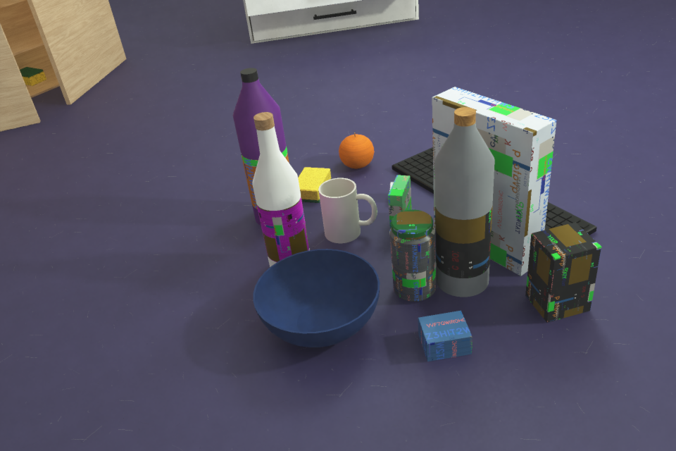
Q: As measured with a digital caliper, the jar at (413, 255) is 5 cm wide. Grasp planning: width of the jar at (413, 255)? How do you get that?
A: True size ~ 5.0 cm, as given
There's nothing to calculate: the width is 5.0 cm.
